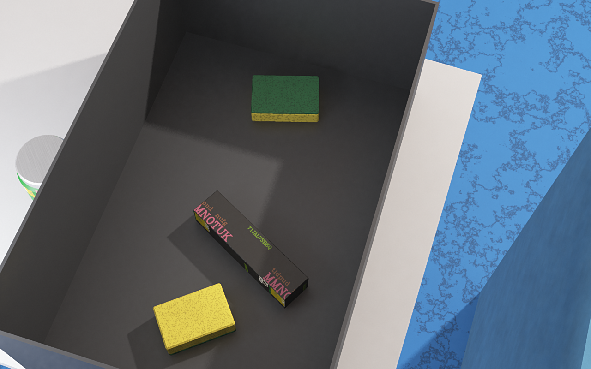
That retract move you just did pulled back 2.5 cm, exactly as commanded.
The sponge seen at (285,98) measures 7.4 cm across.
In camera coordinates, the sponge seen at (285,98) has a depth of 124 cm.
